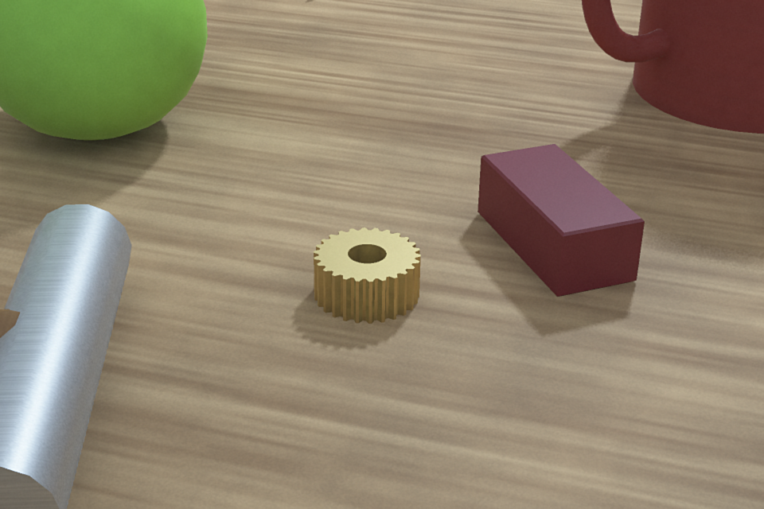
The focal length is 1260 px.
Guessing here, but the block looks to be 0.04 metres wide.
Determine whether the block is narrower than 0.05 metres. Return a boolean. true
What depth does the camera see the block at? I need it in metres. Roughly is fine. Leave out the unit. 0.35
